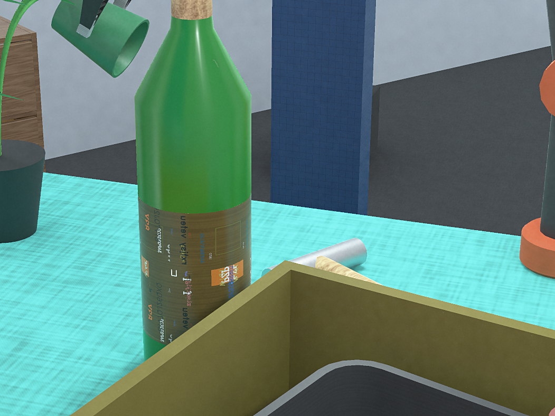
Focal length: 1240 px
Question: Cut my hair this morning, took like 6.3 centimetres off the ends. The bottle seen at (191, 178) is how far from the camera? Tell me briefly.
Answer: Depth: 91.6 centimetres.

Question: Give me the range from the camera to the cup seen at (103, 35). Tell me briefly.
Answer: Close to 130.6 centimetres.

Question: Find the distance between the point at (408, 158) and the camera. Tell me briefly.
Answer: Roughly 398.1 centimetres.

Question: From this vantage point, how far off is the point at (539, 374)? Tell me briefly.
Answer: Depth: 84.1 centimetres.

